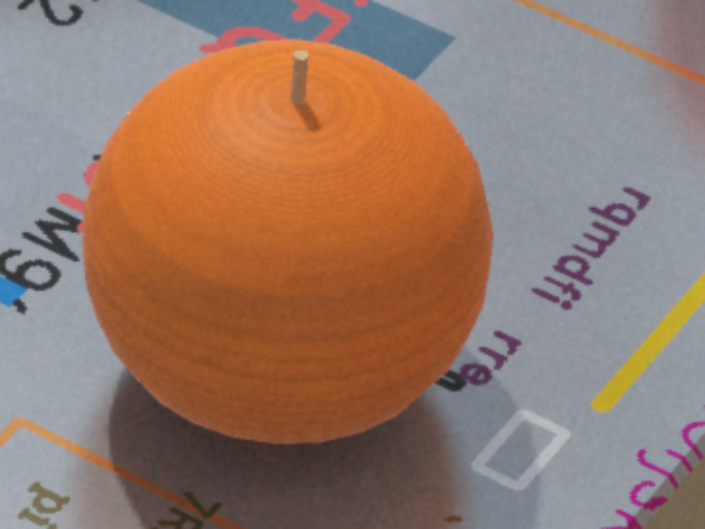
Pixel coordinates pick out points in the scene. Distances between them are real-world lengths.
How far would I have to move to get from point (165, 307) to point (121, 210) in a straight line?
1.9 centimeters.

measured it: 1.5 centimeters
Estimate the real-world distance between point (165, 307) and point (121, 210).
1.5 centimeters.

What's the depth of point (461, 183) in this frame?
71.3 centimeters.

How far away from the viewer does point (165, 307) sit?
70.5 centimeters.

